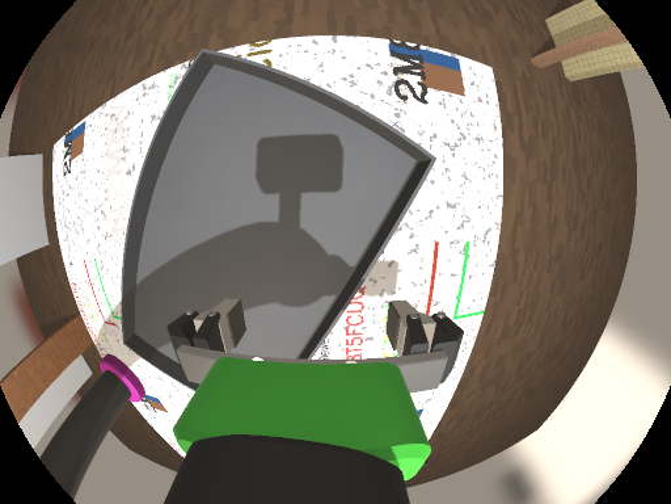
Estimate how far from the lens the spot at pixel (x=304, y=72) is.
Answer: Around 12.6 centimetres.
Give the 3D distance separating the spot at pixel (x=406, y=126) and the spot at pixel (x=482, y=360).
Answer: Around 166.6 centimetres.
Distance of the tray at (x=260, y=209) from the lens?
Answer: Around 15 centimetres.
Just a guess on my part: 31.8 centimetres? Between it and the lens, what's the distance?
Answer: Around 15 centimetres.
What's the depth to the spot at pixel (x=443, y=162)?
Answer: Around 14.9 centimetres.
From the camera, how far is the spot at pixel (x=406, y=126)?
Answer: Around 14.1 centimetres.
